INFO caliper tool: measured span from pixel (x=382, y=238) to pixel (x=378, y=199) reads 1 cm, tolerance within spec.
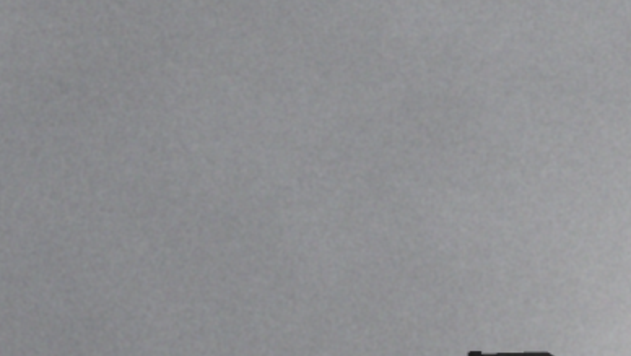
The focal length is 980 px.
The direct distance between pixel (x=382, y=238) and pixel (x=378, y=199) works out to 1 cm.
